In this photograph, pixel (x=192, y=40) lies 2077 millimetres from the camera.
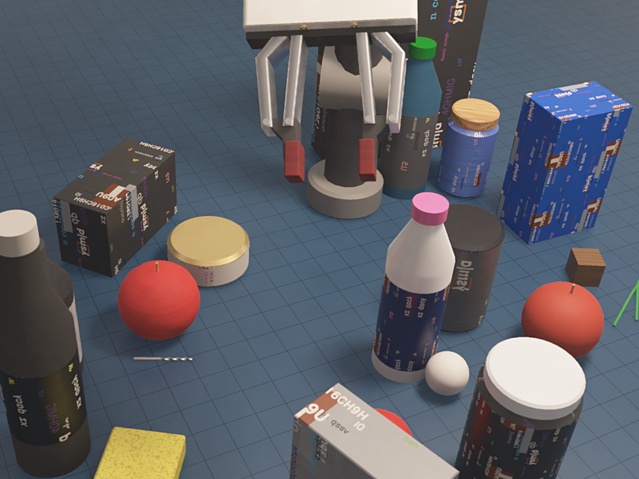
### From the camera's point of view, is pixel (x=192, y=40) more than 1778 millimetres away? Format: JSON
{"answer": true}

